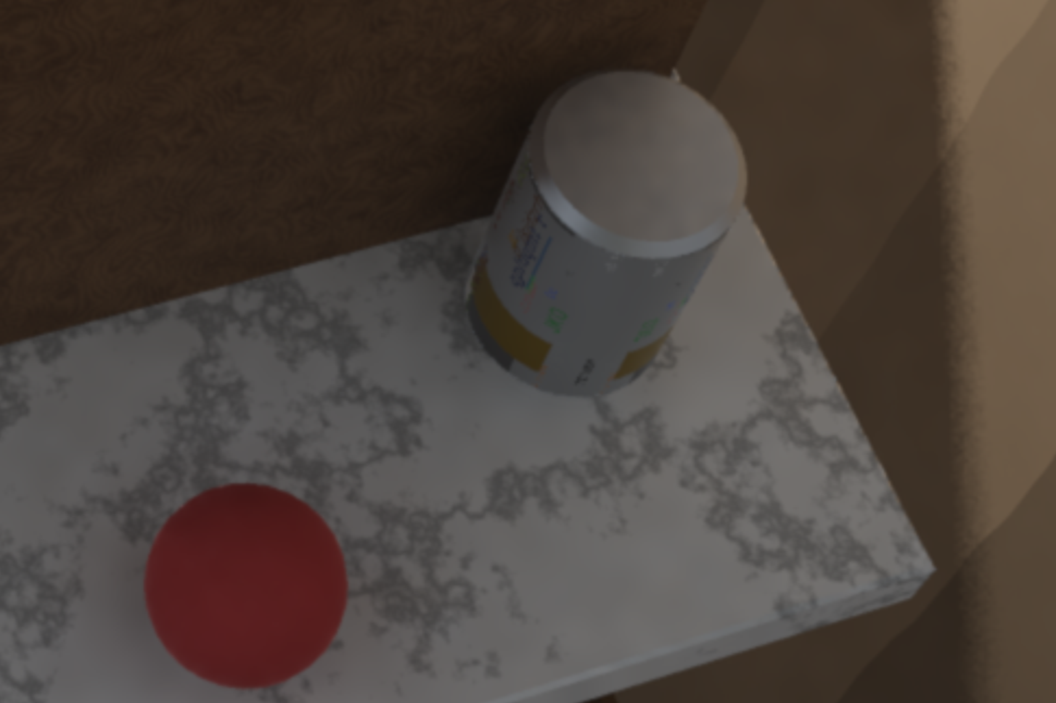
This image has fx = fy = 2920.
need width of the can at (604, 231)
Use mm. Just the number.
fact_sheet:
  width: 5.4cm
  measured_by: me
54
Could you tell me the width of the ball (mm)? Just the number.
49
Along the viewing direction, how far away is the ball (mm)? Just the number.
698
